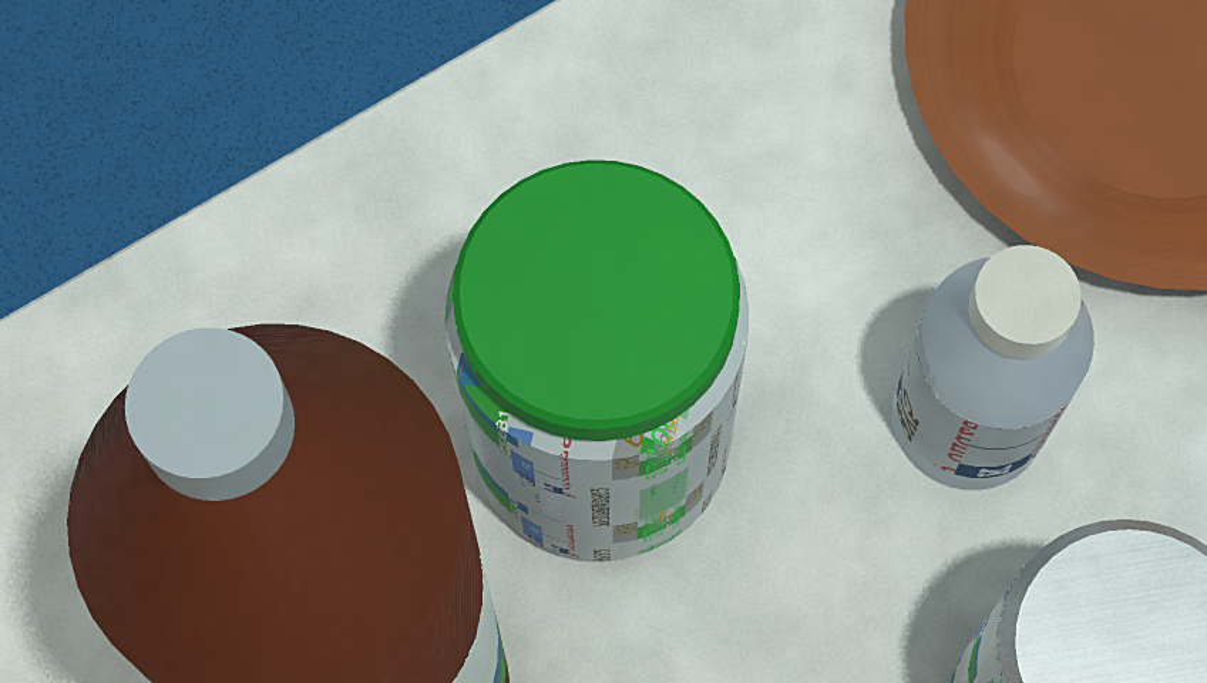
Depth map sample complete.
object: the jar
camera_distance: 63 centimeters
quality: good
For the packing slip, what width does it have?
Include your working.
Distance from the camera ~ 63.0 cm, as given
Endpoints: (451, 359), (743, 359)
Size in the image = 743 - 451 = 292 px
Focal length ~ 2270 px
Physical size = distance from the camera * size in the image / focal length = 63.0 * 292 / 2270 = 8.1 cm
